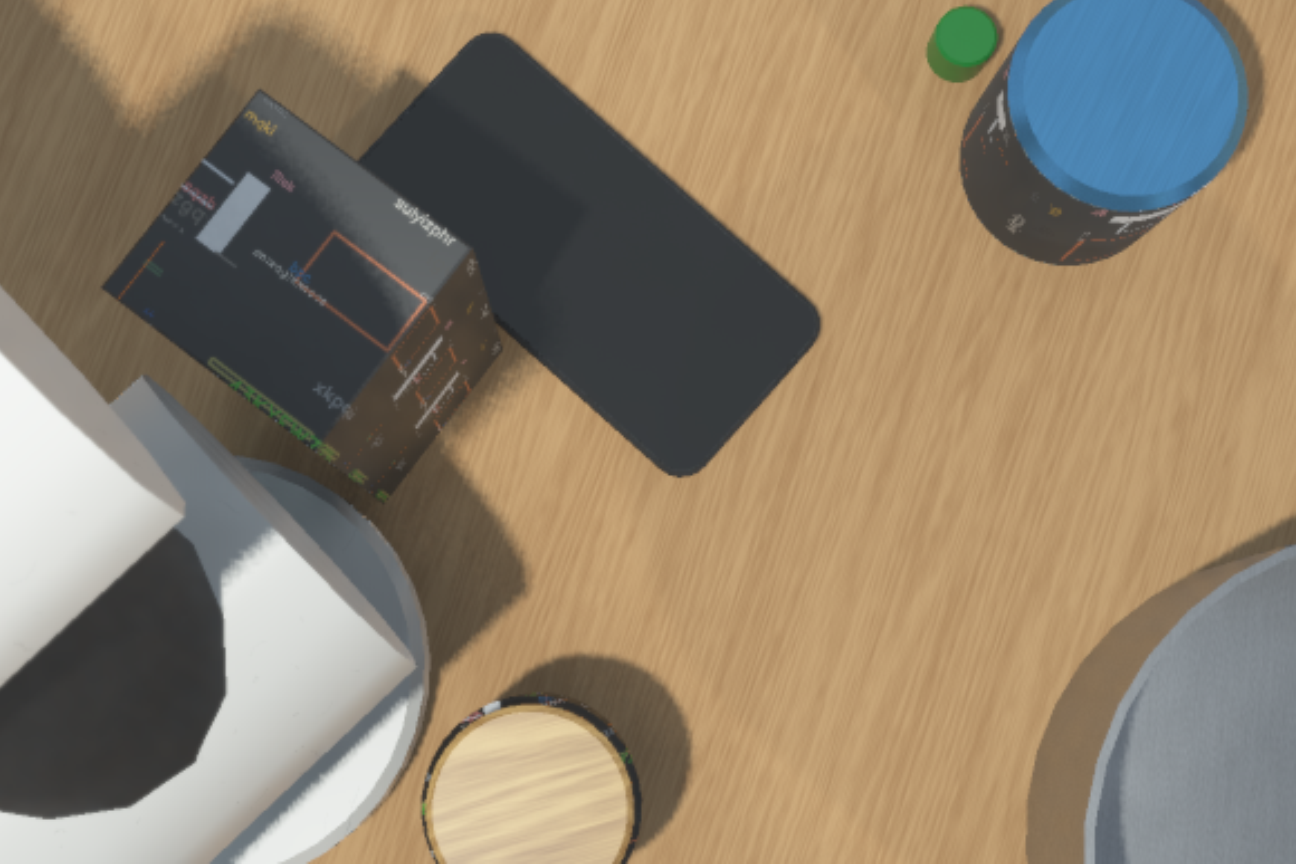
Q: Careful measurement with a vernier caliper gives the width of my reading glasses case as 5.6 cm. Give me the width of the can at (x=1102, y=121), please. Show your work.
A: Depth ≈ 74.8 cm
Edge pixels: (1018, 40), (1180, 203)
Apparent span = √((1180 − 1018)² + (203 − 40)²) = 230 px
Focal length ≈ 2450 px
Real span = depth × apparent span / focal length = 74.8 × 230 / 2450 = 7.0 cm
